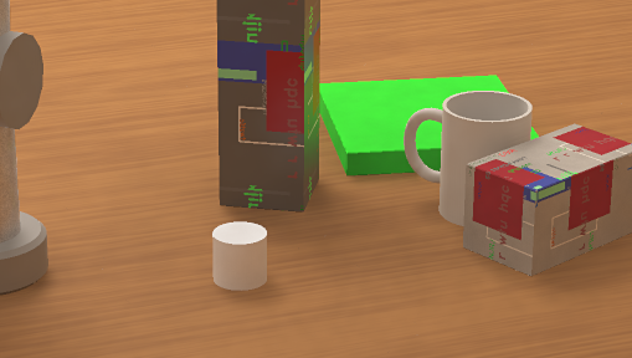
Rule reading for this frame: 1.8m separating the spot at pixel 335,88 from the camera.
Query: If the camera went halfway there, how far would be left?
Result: 0.9m
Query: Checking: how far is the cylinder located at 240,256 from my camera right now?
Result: 1.45m
